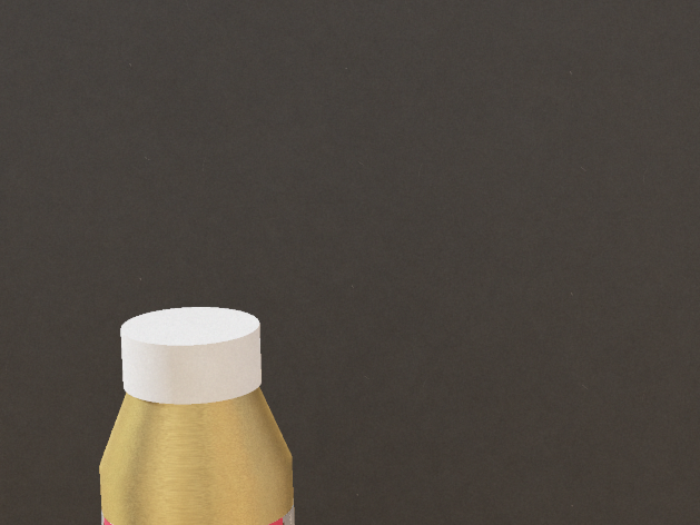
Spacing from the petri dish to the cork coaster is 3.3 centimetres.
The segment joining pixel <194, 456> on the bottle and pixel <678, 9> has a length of 16.2 centimetres.
